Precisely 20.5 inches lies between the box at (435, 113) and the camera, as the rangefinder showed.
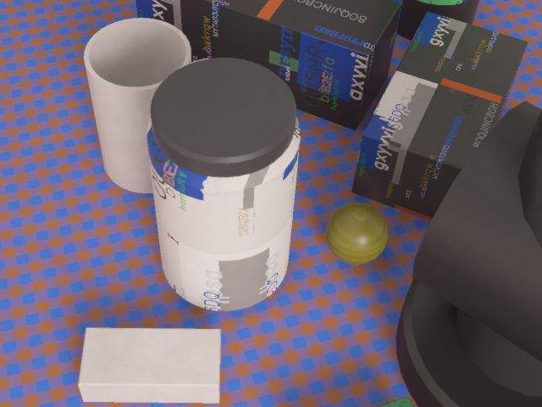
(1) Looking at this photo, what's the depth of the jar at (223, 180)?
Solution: 15.6 inches
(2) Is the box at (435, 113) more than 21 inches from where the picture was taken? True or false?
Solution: false
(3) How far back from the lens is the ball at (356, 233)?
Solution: 19.3 inches
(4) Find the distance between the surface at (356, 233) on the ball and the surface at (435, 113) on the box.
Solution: 3.8 inches
